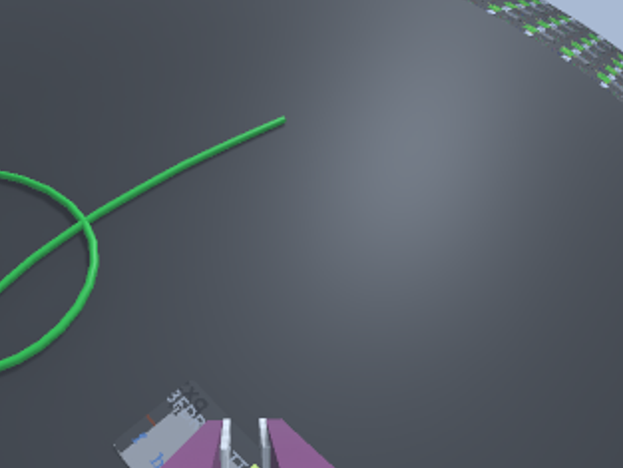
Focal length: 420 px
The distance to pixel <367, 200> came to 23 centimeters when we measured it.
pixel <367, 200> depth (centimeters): 23
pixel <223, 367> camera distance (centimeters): 16.3
